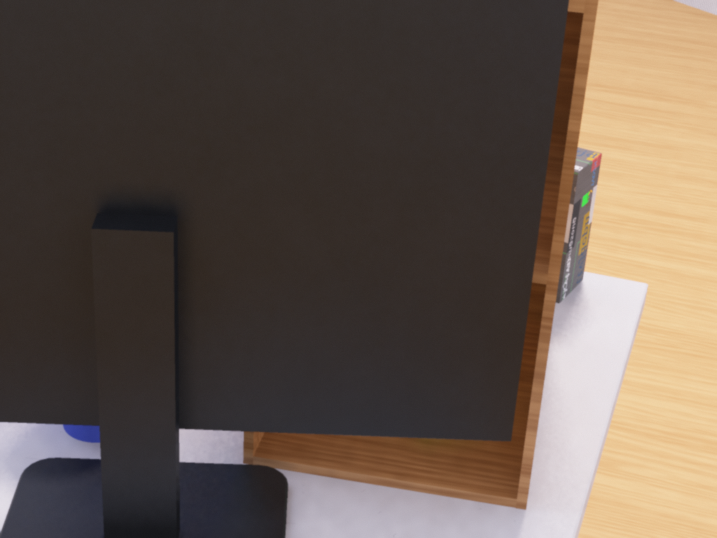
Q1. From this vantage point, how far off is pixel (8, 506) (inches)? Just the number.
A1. 41.7

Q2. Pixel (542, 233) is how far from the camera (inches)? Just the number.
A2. 41.6

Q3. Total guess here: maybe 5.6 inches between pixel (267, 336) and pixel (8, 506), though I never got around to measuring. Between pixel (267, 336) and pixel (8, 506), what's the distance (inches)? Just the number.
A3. 11

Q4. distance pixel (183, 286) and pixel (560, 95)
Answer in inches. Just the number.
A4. 19

